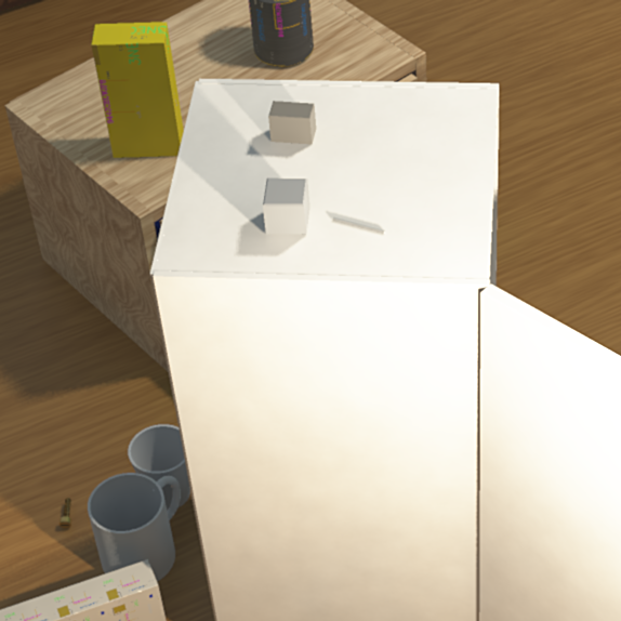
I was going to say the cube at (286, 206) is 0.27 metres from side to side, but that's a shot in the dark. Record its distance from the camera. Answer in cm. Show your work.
Real size ≈ 4.3 cm
Edges: (263, 206), (309, 206)
Apparent size = 309 − 263 = 46 px
Focal length ≈ 1760 px
Distance from the camera = focal length × real size / apparent size = 1760 × 4.3 / 46 = 164.5 cm
